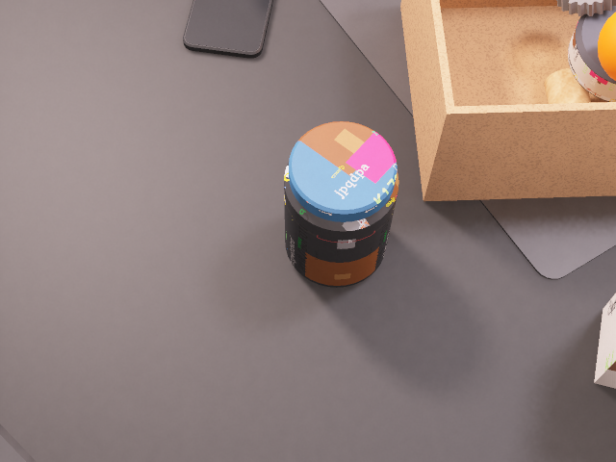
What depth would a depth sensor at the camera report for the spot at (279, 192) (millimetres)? Approx. 711 millimetres
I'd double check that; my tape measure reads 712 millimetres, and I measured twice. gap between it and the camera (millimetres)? 712 millimetres
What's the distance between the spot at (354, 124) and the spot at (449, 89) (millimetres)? Approx. 70 millimetres
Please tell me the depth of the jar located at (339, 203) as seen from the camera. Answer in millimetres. Approx. 574 millimetres
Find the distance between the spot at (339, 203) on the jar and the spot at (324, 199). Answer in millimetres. Approx. 10 millimetres
